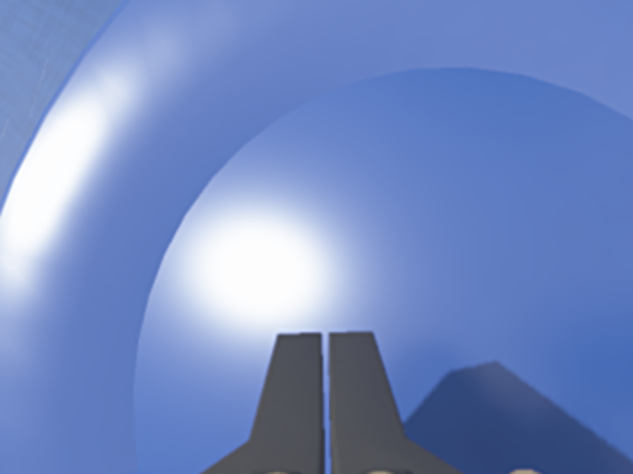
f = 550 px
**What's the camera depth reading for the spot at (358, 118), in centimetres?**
12.2

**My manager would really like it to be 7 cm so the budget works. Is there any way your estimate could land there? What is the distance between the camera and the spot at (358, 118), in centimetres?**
12.2

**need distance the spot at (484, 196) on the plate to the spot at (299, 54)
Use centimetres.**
5.6

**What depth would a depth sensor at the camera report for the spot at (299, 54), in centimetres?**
12.9

